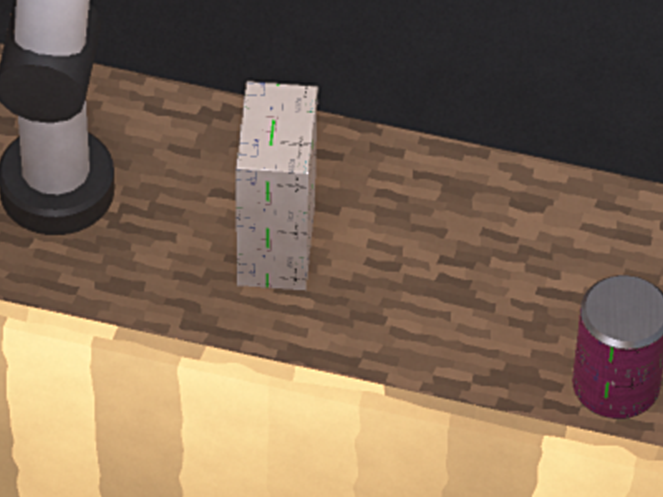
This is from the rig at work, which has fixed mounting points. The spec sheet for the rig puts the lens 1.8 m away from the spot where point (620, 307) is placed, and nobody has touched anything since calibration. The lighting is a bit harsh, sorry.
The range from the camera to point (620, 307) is 1.8 m.
